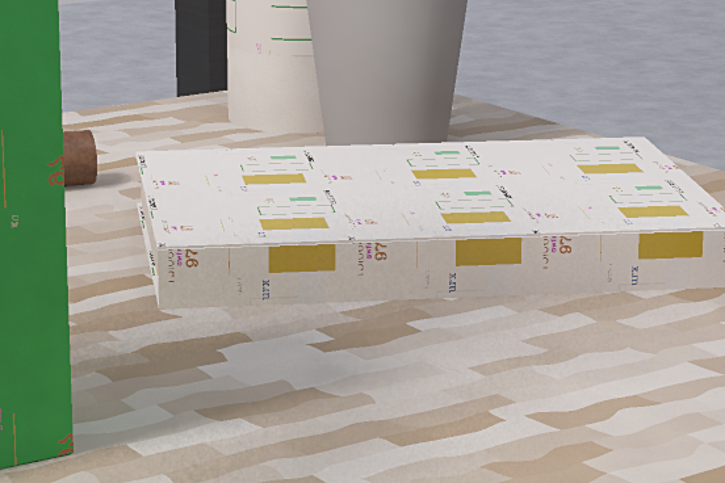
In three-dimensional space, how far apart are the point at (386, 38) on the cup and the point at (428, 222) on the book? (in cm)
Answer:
The distance is about 19.5 centimeters.
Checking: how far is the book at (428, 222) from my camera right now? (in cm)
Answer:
Looks like 95.5 centimeters.
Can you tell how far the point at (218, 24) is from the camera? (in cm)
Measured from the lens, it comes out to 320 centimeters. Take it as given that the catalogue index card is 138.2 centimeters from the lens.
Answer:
That's given as 320 centimeters.
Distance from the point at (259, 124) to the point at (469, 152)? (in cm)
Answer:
I get 18.6 centimeters.
